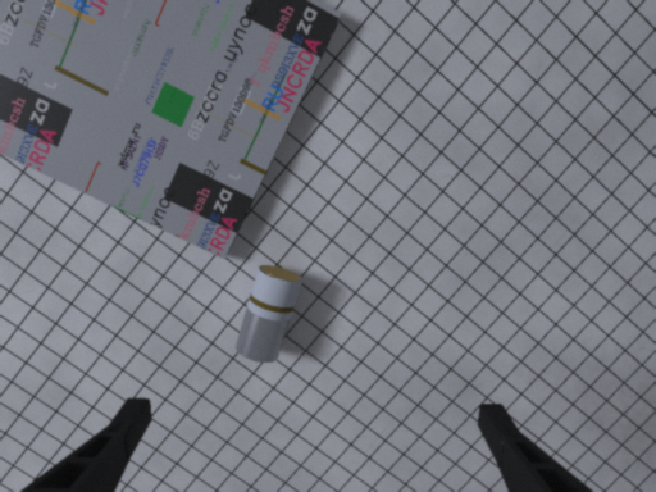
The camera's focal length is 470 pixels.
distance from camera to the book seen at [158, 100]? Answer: Around 250 millimeters
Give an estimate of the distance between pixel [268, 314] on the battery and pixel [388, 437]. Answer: Around 122 millimeters
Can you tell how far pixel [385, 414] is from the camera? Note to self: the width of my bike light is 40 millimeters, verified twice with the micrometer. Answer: Around 302 millimeters
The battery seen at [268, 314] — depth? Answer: Around 259 millimeters
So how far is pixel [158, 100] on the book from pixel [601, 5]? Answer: Around 248 millimeters
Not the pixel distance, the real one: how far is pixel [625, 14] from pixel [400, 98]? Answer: Around 133 millimeters
